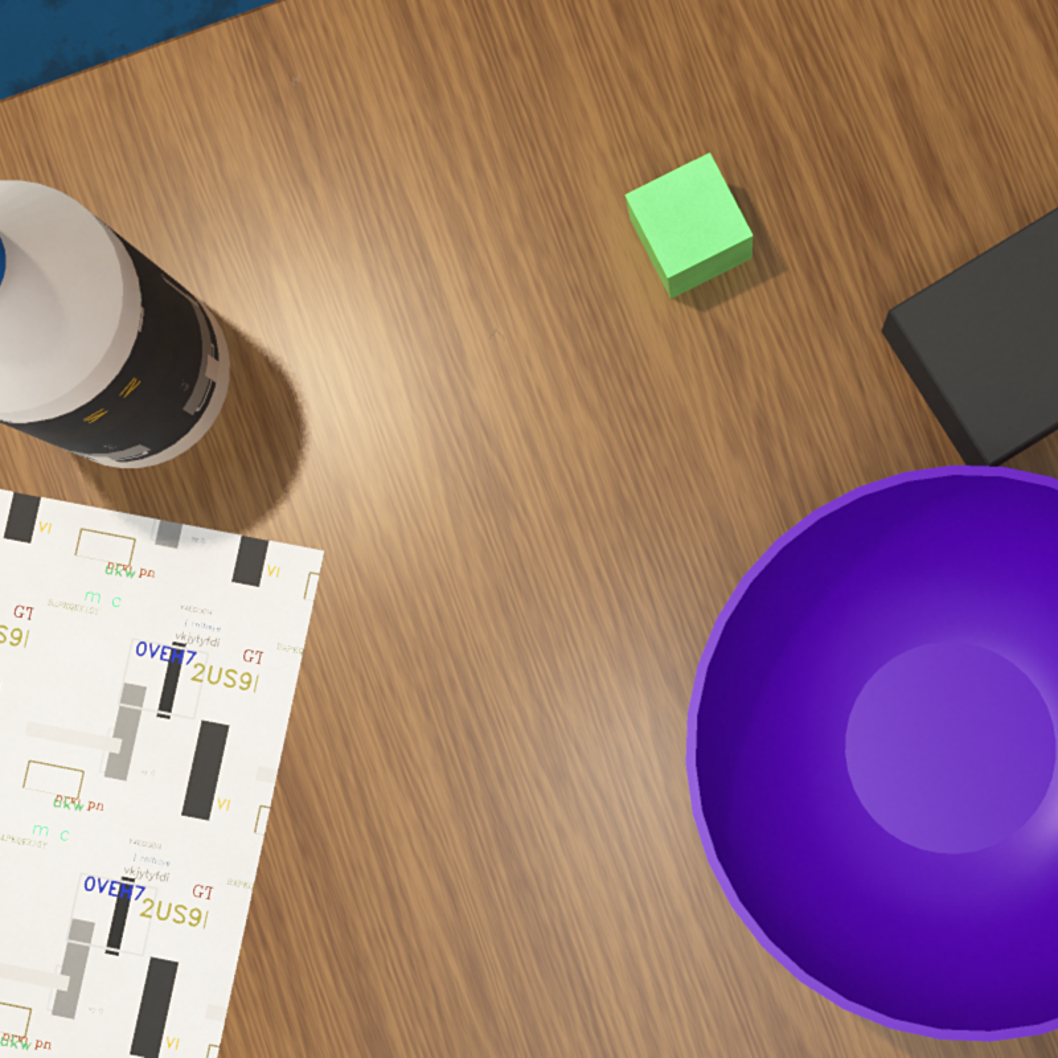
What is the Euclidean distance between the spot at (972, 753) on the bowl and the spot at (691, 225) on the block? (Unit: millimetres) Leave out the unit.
201
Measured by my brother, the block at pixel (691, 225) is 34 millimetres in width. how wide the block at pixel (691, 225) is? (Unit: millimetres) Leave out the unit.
34
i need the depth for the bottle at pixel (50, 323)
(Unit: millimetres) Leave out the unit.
547
